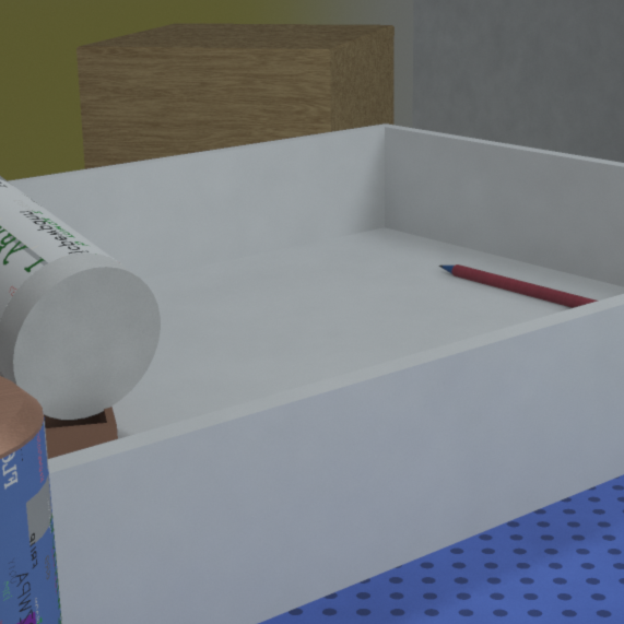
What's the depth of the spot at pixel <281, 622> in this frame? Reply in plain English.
It's roughly 0.45 meters from the lens.

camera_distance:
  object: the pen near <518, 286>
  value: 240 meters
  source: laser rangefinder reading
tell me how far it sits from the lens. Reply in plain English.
It looks closer to 0.811 meters, so I'd double-check that 240 meters.

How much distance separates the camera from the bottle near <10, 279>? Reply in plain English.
0.55 meters or so.

